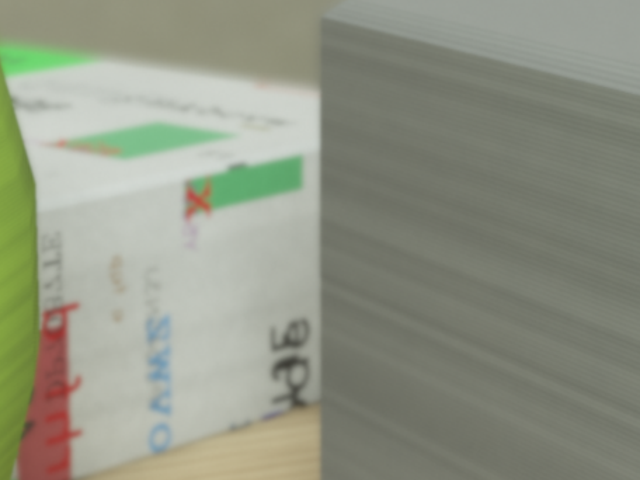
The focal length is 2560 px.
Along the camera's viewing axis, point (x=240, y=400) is 25 cm out.
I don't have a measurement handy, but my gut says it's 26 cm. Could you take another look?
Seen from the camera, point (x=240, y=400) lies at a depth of 25 cm.
